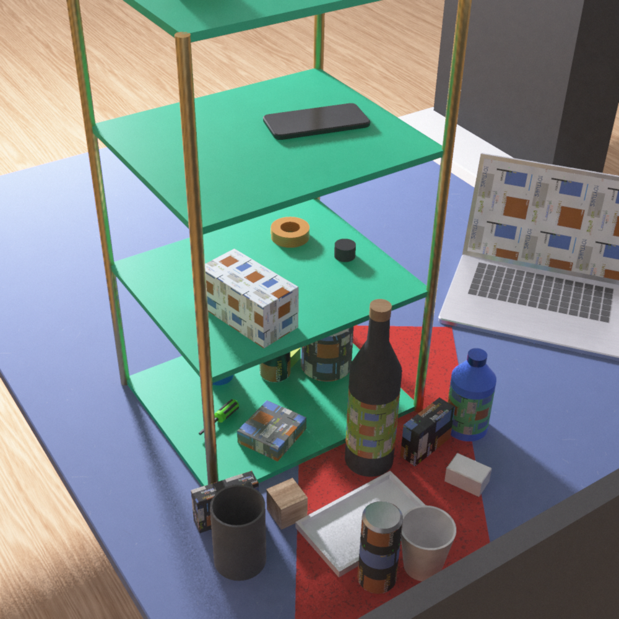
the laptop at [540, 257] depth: 1.87 meters
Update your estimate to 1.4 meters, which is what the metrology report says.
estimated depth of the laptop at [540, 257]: 1.4 meters
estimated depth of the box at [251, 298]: 0.96 meters
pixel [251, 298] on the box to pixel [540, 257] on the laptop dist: 0.6 meters
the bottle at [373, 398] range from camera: 1.01 meters
